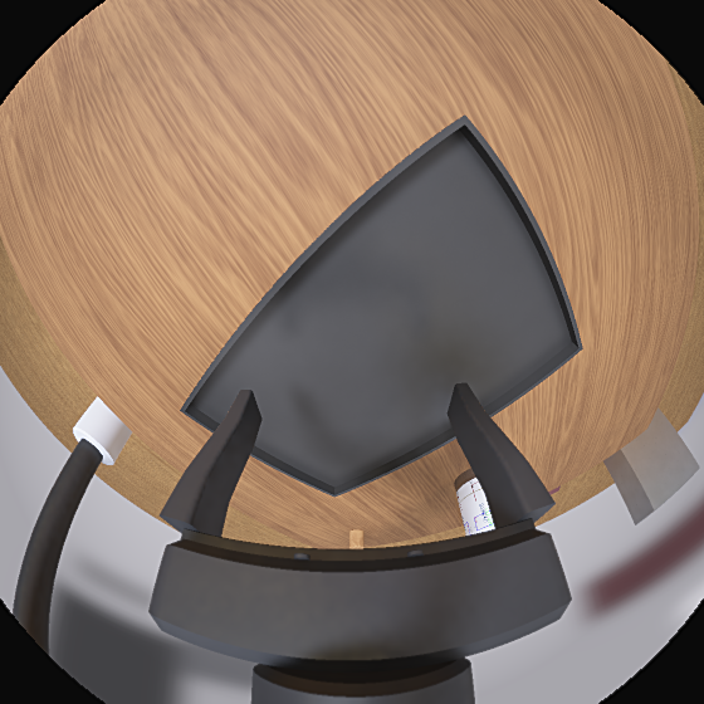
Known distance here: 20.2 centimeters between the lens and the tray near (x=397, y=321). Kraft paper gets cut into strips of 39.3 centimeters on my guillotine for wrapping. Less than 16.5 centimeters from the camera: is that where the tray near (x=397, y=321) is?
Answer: No
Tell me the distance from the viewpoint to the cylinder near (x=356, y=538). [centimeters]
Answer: 44.6
